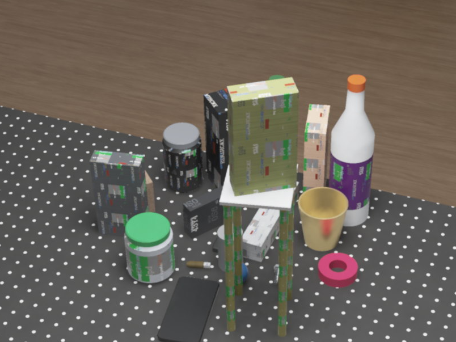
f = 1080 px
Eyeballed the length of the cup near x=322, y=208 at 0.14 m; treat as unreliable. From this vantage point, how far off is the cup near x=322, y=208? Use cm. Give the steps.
Real size ≈ 11.5 cm
Endpoints: (323, 187), (323, 250)
Apparent size = 250 - 187 = 63 px
Distance from the camera = focal length × real size / apparent size = 1080 × 11.5 / 63 = 197.1 cm
